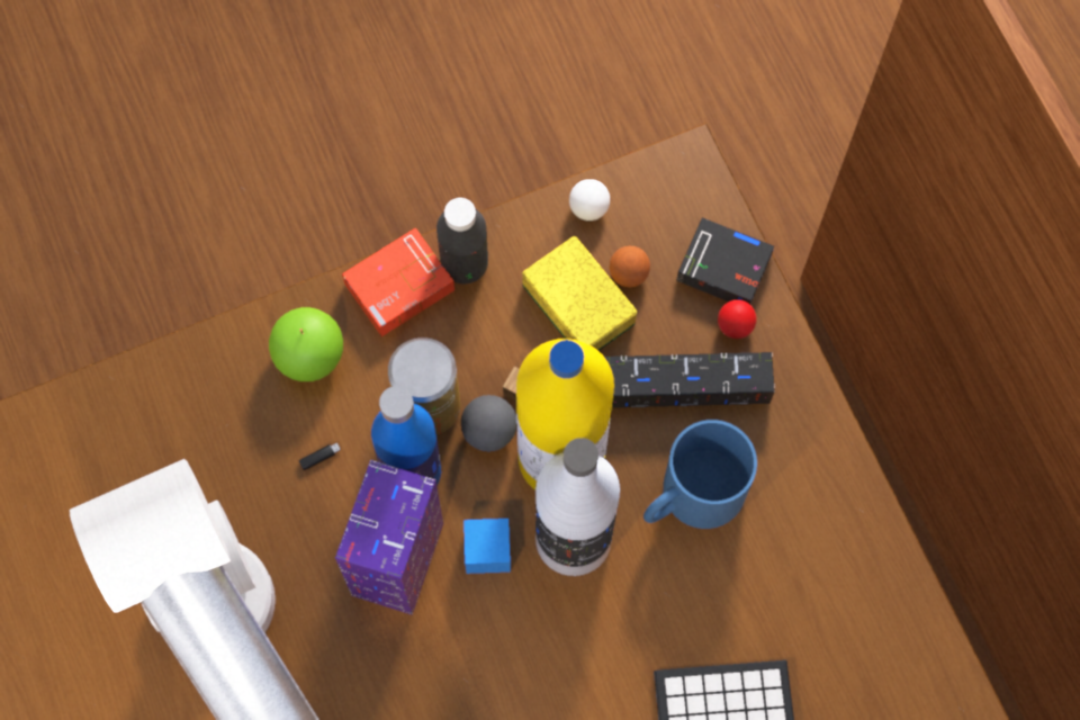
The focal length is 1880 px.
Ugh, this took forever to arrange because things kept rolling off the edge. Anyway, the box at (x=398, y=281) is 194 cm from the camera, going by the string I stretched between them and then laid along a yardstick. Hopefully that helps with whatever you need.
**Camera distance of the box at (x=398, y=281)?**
194 cm

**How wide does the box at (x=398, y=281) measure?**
around 9 cm

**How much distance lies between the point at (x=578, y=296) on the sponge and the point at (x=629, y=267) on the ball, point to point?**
around 6 cm

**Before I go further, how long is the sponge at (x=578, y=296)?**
around 11 cm

